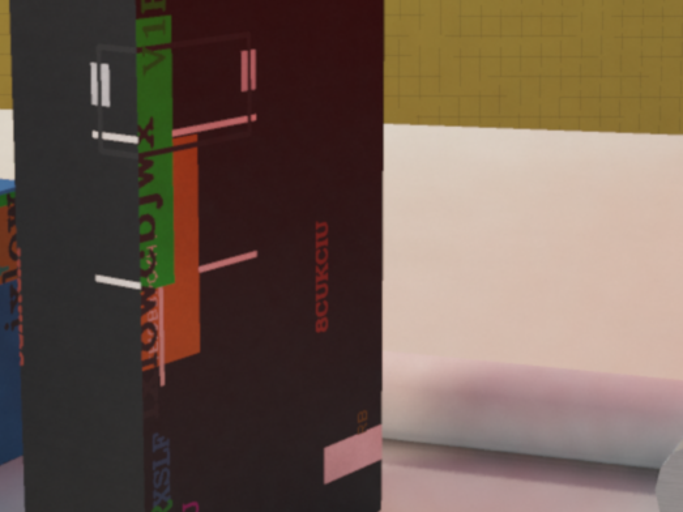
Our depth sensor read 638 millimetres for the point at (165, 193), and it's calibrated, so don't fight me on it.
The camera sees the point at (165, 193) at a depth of 638 millimetres.
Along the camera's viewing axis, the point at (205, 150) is 651 millimetres out.
